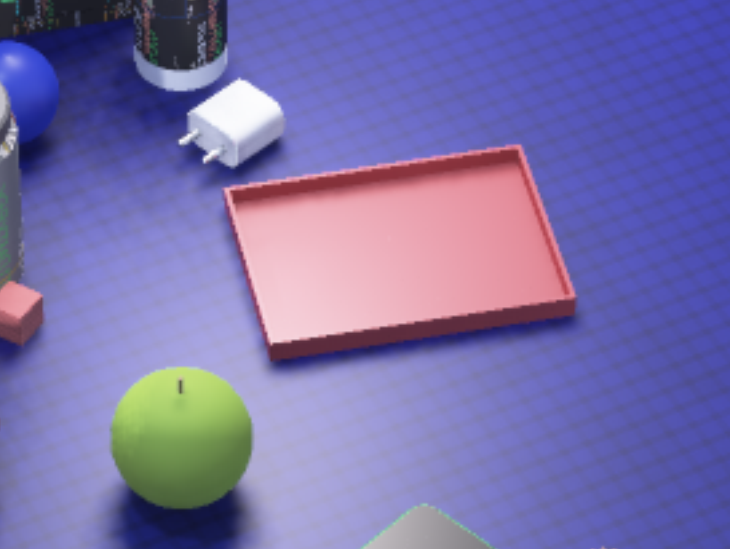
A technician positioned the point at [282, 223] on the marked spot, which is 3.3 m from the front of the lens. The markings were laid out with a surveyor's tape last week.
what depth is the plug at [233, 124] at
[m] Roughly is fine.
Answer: 3.3 m.
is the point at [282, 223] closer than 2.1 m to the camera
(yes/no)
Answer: No.
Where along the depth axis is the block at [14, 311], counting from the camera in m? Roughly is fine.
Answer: 3.2 m.
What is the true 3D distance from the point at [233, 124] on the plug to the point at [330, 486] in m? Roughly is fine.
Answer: 0.3 m.
